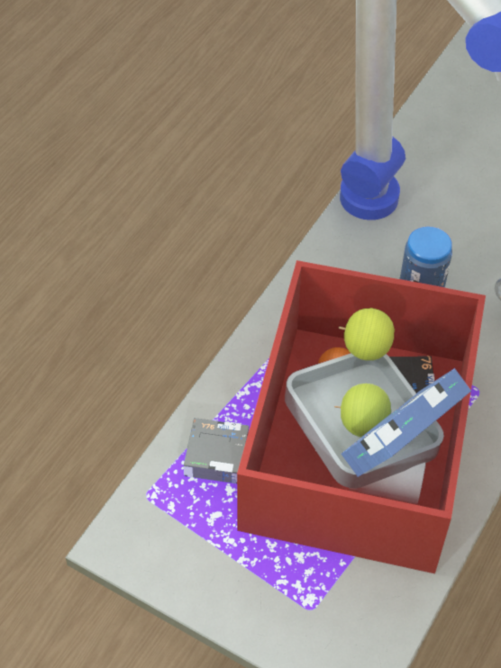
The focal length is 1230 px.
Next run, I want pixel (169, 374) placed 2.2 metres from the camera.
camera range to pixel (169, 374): 2.77 metres
